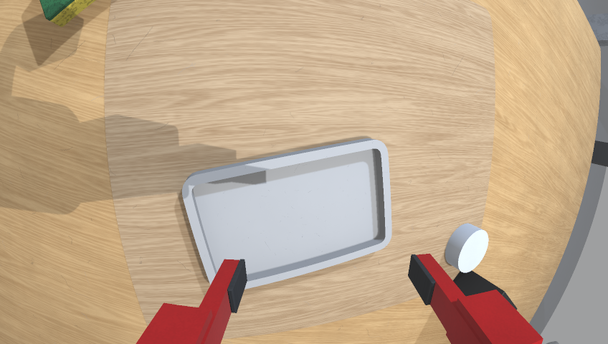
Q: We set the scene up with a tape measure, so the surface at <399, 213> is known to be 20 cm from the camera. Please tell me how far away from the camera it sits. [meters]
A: 0.2
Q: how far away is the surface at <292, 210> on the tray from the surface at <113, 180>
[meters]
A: 0.114
